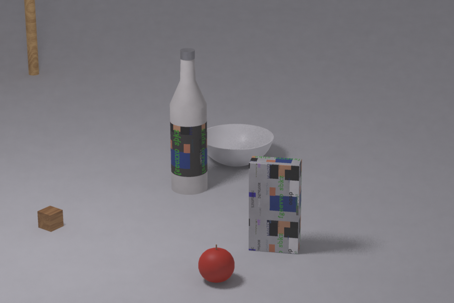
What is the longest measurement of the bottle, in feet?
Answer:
1 foot
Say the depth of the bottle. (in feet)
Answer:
8.6 feet
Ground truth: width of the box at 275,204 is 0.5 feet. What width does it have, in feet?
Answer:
0.5 feet
